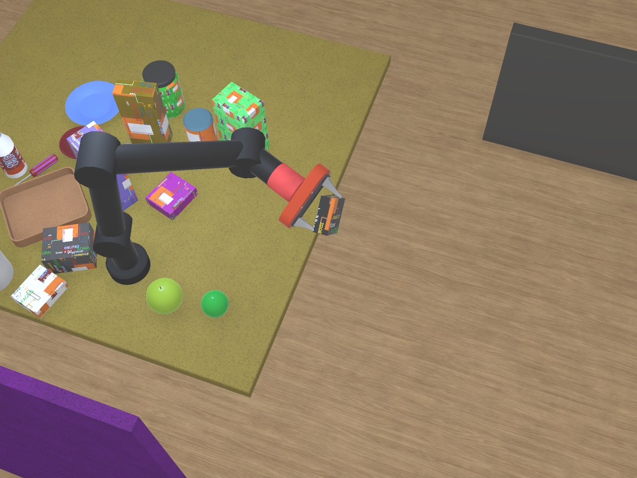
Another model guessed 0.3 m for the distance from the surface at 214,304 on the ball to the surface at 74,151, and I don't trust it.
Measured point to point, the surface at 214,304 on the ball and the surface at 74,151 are 0.4 m apart.
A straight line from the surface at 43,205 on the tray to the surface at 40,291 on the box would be 0.2 m long.
